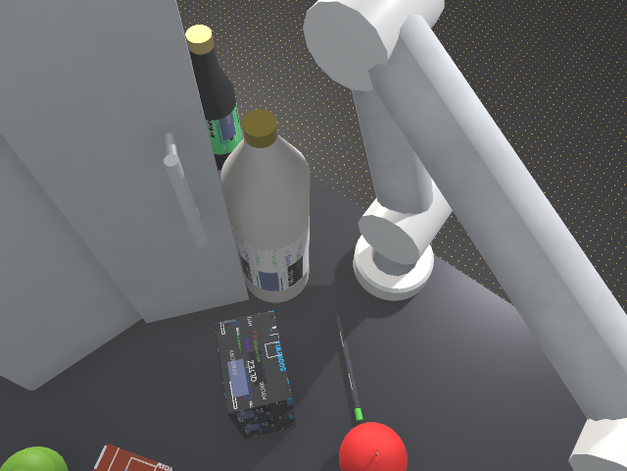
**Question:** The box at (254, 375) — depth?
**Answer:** 20.8 inches

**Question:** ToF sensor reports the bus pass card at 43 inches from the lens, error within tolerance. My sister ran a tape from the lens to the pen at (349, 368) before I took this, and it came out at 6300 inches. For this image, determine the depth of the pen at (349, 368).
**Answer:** 6300 inches can't be right. It looks like about 26.8 inches.

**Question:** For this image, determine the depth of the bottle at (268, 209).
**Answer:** 20.5 inches

